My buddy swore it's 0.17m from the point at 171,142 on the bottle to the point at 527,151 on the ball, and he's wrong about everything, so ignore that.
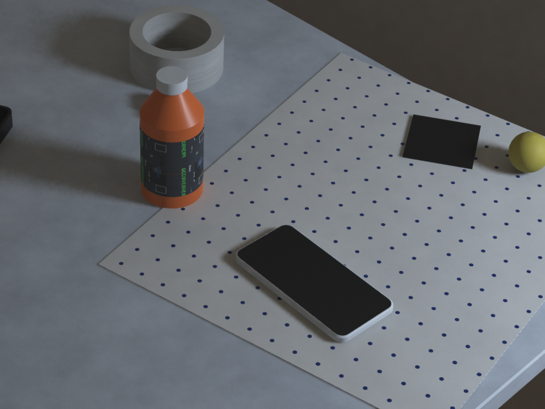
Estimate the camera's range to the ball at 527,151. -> about 1.57m
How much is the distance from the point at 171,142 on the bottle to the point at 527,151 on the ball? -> about 0.37m
